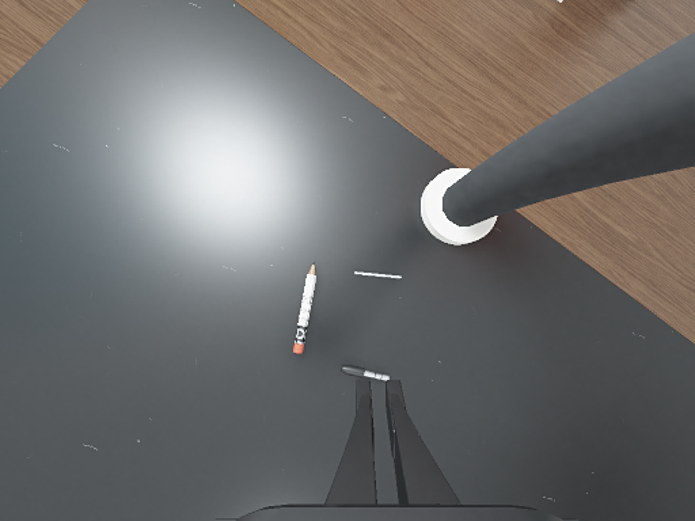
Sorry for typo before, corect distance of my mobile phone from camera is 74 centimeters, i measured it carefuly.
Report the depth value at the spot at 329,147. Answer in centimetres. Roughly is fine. 40 centimeters
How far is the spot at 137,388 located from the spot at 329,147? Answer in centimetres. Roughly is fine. 34 centimeters
